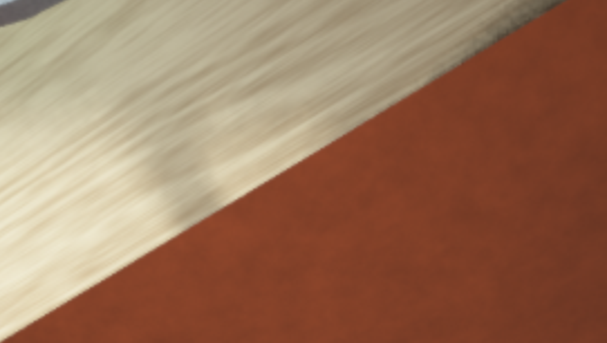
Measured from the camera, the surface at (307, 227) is 41.8 in away.
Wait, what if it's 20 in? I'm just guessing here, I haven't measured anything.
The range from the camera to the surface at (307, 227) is 41.8 in.
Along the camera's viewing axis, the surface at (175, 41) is 5.7 in out.
